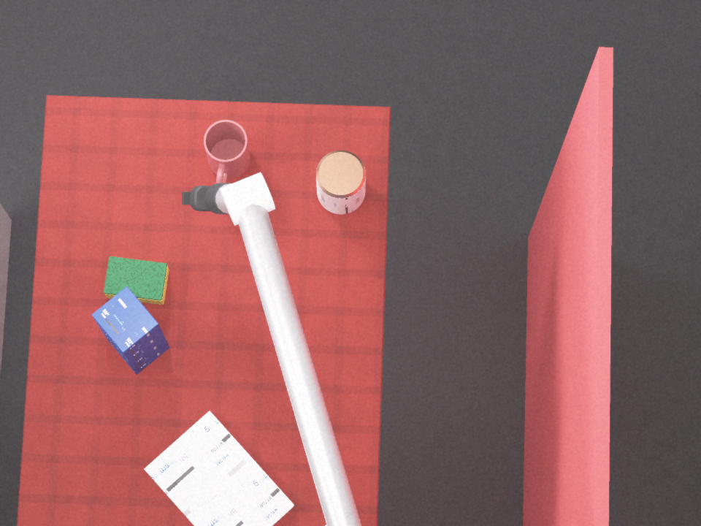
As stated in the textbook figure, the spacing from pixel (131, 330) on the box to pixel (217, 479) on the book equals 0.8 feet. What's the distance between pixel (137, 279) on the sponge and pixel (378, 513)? 2.9 feet
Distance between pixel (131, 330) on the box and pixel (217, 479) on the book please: 0.8 feet
